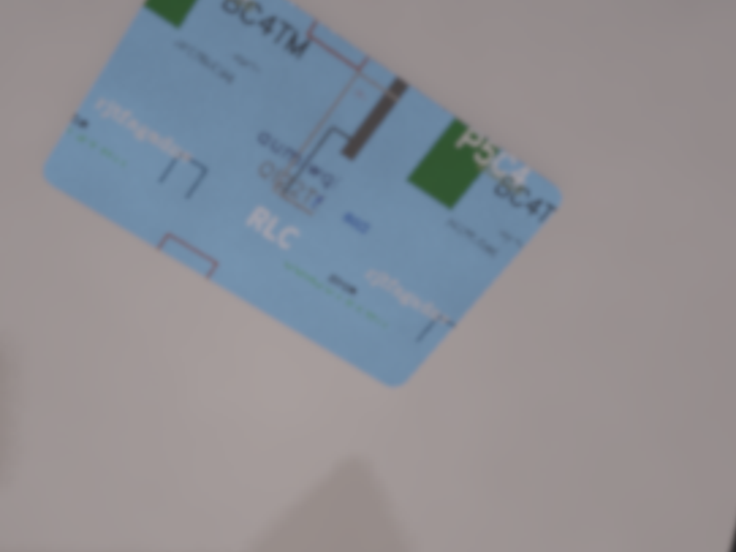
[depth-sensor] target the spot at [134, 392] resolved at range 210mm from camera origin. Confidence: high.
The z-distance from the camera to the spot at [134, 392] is 210mm.
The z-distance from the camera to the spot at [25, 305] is 199mm.
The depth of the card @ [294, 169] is 190mm.
